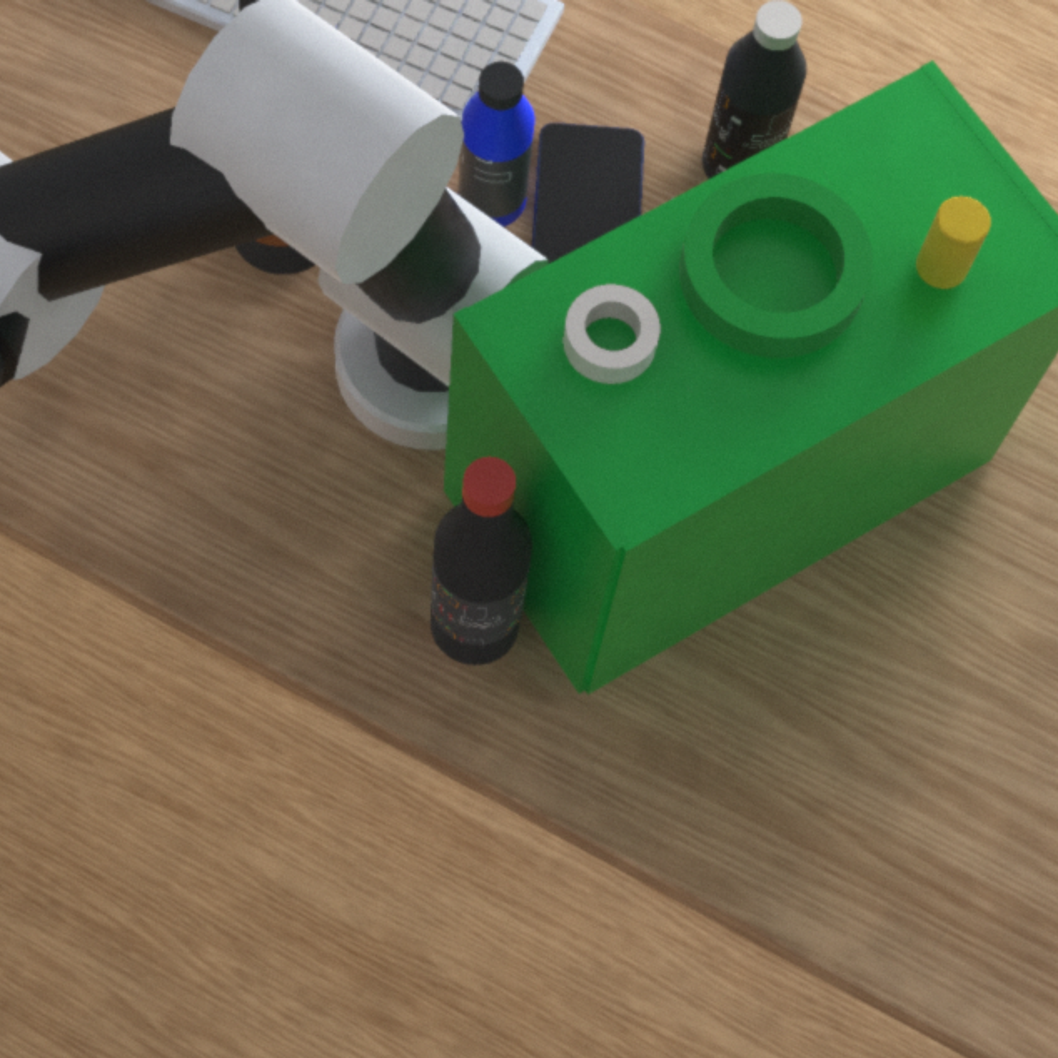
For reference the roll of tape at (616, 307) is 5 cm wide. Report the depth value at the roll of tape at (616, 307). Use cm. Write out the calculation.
True size = 5.0 cm (given)
Edges: (564, 334), (658, 334)
Apparent size = 658 - 564 = 94 px
Focal length ~ 2130 px
Depth = focal length * true size / apparent size = 2130 * 5.0 / 94 = 113.3 cm
